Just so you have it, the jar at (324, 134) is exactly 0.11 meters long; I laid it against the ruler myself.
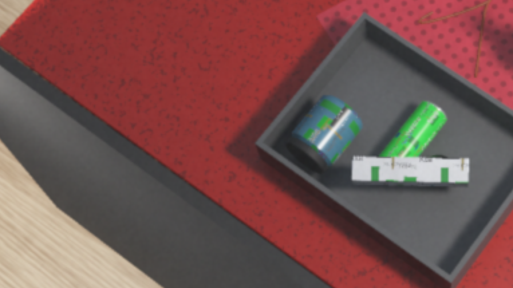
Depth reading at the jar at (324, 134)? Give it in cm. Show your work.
Actual size ≈ 11.0 cm (as stated)
Edge pixels: (301, 161), (347, 105)
Apparent size = sqrt((347 - 301)^2 + (161 - 105)^2) = 72 px
Focal length ≈ 1330 px
Depth = focal length * actual size / apparent size = 1330 * 11.0 / 72 = 203.2 cm
